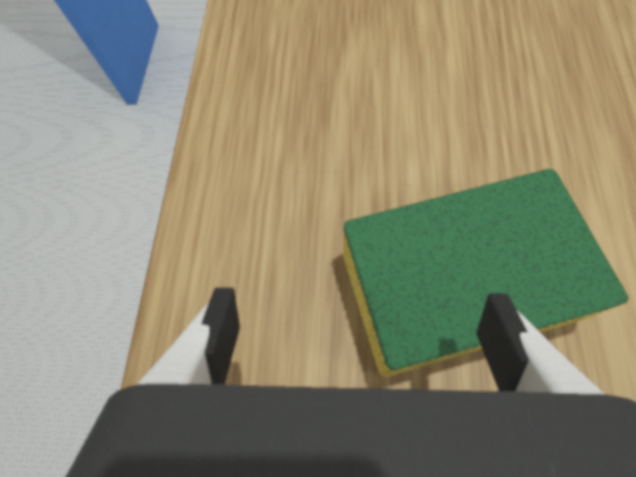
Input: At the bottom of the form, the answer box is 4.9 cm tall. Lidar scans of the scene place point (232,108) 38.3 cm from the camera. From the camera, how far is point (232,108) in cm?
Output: 38.3
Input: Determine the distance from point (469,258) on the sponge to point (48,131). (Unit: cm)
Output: 196.5
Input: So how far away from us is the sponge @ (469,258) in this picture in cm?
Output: 25.1
